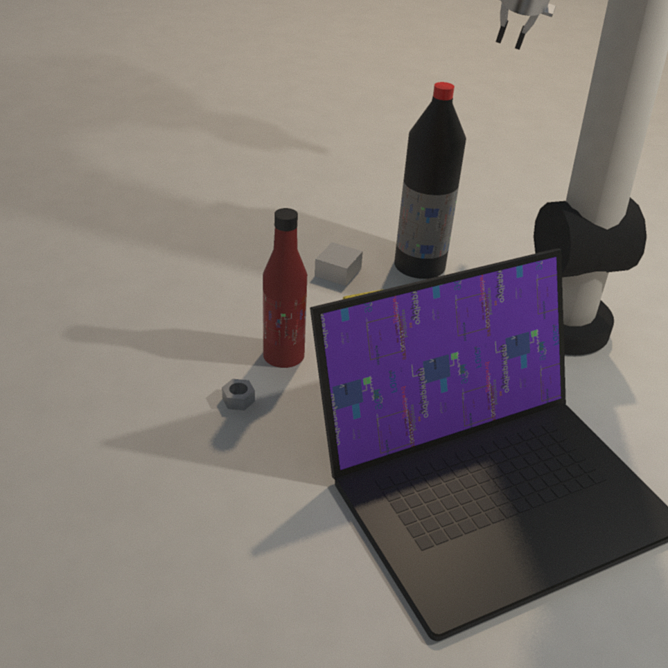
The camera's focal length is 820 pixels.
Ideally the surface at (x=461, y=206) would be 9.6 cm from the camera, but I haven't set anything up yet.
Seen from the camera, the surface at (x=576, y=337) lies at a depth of 119.1 cm.
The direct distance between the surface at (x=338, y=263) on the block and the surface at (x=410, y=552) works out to 55.1 cm.
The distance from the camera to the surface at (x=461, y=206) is 155.9 cm.
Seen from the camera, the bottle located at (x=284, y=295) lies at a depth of 108 cm.
